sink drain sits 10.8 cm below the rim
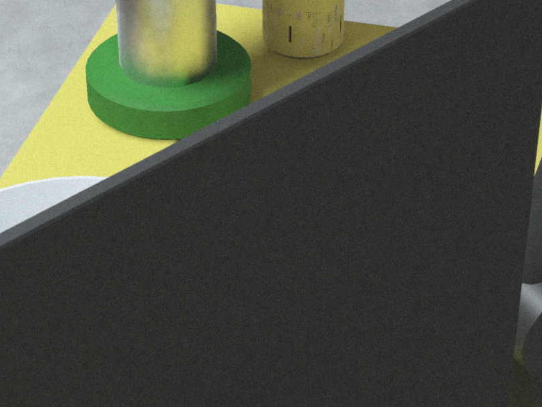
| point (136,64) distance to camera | 142.1 cm |
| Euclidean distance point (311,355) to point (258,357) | 3.8 cm |
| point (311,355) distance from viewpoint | 76.8 cm |
